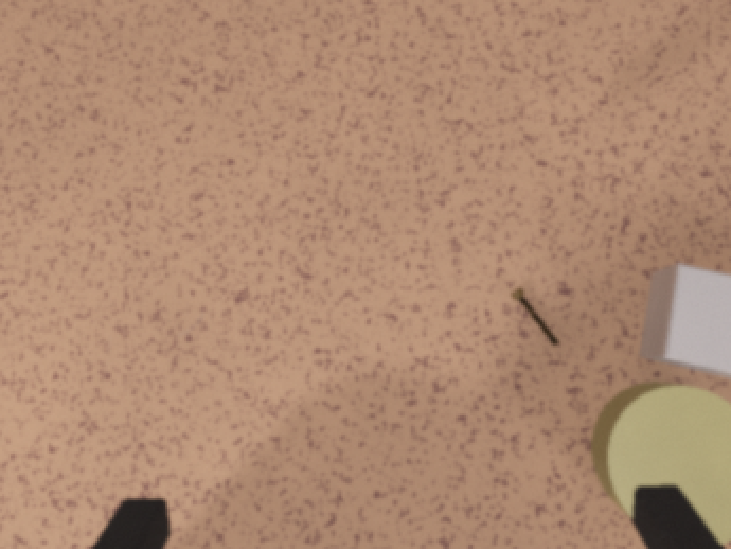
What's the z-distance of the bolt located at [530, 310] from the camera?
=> roughly 20.8cm
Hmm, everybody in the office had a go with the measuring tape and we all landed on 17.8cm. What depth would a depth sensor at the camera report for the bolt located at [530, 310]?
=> 17.8cm
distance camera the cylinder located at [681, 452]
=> roughly 15.4cm
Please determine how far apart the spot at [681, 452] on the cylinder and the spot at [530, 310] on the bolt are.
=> roughly 5.4cm
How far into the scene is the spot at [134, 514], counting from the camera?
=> roughly 9.3cm
